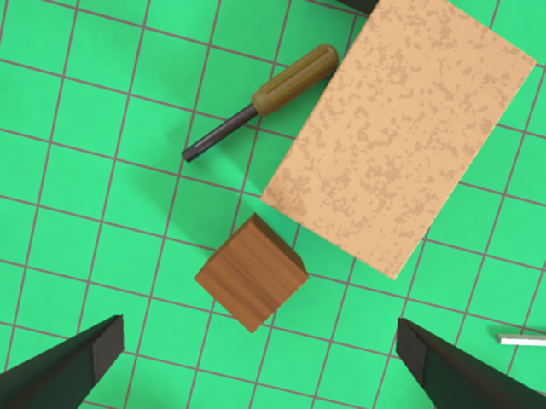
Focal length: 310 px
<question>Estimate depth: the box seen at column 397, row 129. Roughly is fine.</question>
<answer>about 15 centimeters</answer>
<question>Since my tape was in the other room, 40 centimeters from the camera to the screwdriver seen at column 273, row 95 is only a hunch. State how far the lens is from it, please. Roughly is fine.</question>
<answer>about 19 centimeters</answer>
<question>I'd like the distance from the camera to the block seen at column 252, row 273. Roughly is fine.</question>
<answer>about 17 centimeters</answer>
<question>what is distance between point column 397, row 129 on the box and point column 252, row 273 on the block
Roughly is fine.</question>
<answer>about 10 centimeters</answer>
